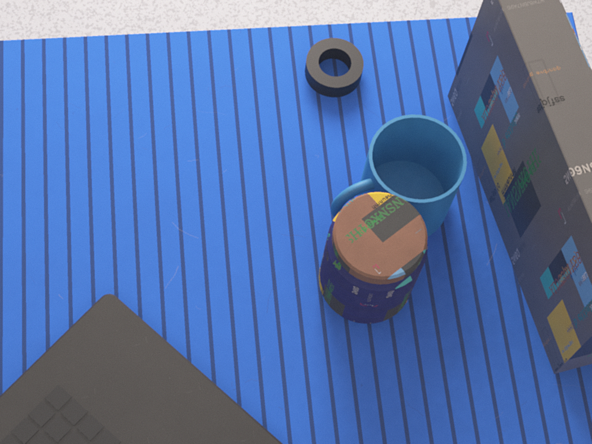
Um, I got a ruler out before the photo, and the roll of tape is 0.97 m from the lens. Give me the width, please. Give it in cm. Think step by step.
Depth = 97.0 cm (given)
Edge pixels: (306, 62), (362, 72)
Span in the image = √((362 − 306)² + (72 − 62)²) = 57 px
Focal length ≈ 1120 px
Physical span = depth × span in the image ÷ focal length = 97.0 × 57 ÷ 1120 = 4.9 cm
